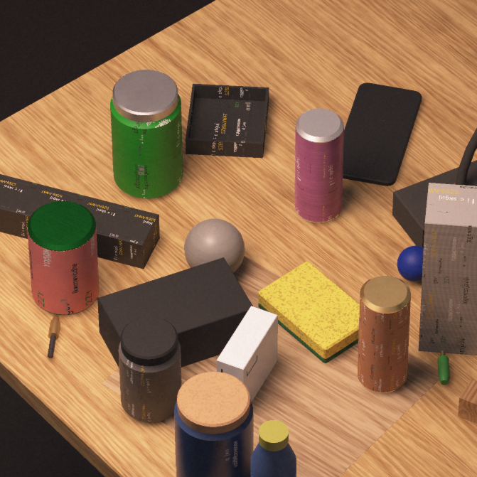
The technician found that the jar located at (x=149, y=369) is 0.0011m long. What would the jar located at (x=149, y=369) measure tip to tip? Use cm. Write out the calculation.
0.0011m can't be right, so I'll go by the picture.
Depth ≈ 355.3 cm
Edges: (148, 316), (151, 421)
Size in the image = √((151 - 148)² + (421 - 316)²) = 105 px
Focal length ≈ 3390 px
Real size = depth · size in the image / focal length = 355.3 · 105 / 3390 = 11.0 cm
